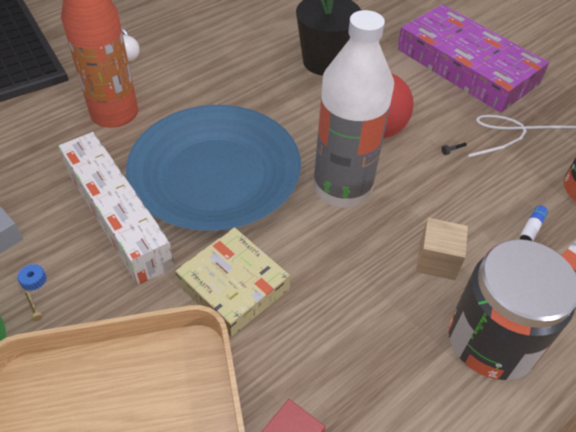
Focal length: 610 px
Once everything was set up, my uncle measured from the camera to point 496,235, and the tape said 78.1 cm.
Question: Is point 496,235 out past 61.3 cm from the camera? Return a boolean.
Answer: True

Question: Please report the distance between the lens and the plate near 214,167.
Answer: 83.6 cm

